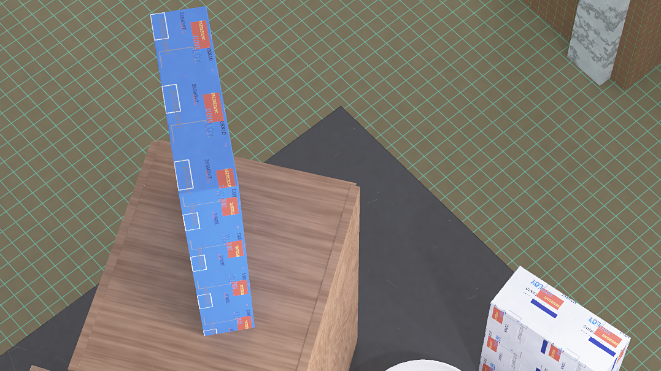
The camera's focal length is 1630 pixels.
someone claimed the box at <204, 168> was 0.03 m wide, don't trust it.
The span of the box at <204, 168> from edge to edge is 0.05 m.
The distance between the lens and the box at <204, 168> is 1.44 m.
